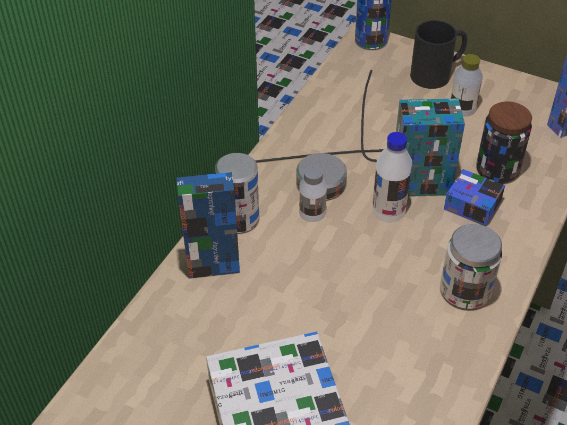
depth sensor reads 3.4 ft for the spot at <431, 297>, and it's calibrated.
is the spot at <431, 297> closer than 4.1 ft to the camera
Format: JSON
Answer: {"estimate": true}
